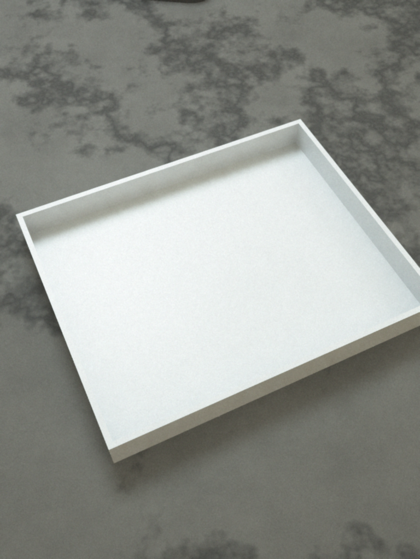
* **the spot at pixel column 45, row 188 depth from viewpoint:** 47.8cm
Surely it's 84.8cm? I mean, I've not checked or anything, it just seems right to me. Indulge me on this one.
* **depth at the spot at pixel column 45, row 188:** 47.8cm
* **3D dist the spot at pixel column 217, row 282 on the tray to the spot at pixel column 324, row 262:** 7.6cm
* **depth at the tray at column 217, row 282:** 42.7cm
